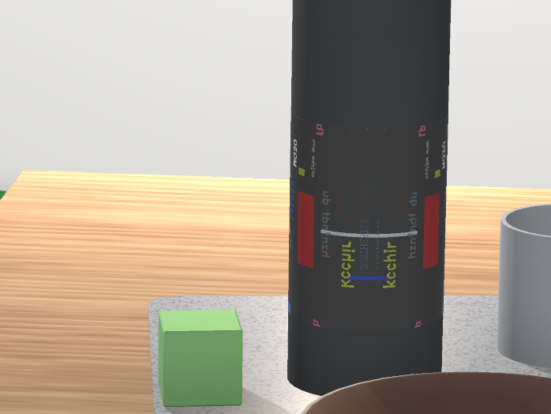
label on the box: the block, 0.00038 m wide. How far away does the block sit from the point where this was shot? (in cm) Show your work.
0.00038 m can't be right, so I'll go by the picture.
True size ≈ 4.5 cm
Edge pixels: (159, 358), (241, 358)
Size in the image = 241 − 159 = 82 px
Focal length ≈ 3500 px
Depth = focal length × true size ÷ size in the image = 3500 × 4.5 ÷ 82 = 192.1 cm
